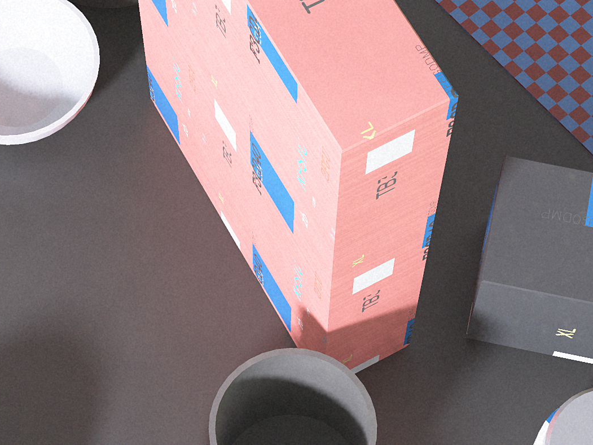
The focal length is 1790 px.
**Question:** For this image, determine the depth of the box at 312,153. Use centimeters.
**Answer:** 72.4 centimetres

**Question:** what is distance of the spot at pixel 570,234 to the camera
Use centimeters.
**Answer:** 88.3 centimetres

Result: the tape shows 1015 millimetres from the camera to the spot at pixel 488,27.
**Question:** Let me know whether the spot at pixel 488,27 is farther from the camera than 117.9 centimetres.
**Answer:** Nope

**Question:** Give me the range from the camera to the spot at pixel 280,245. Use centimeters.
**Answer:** 85.7 centimetres

